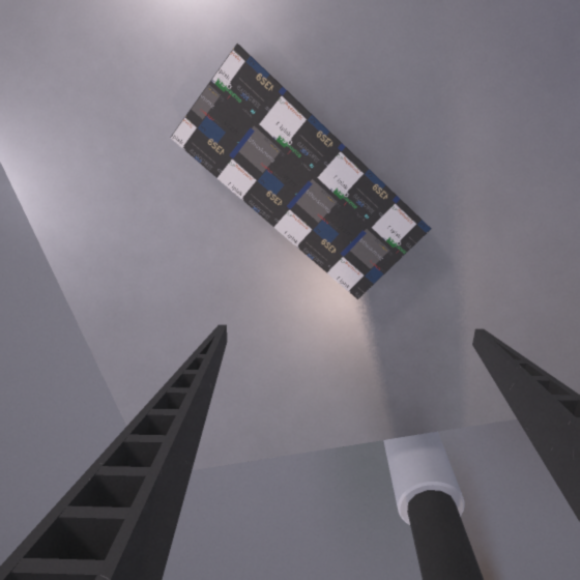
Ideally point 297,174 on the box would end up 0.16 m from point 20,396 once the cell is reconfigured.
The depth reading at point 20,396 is 1.732 m.
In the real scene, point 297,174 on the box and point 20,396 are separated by 1.82 m, point to point.
